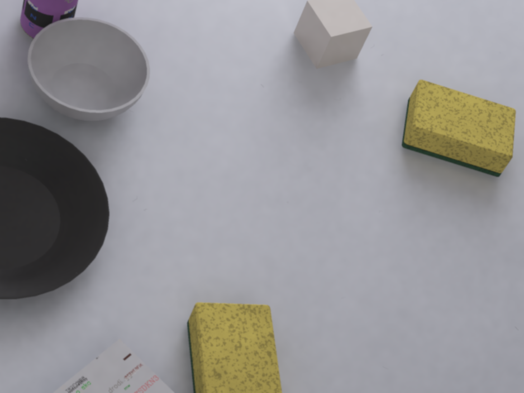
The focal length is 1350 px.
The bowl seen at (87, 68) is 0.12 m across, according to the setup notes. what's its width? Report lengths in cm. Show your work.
Real size = 12.0 cm, as given
Answer: 12.0 cm
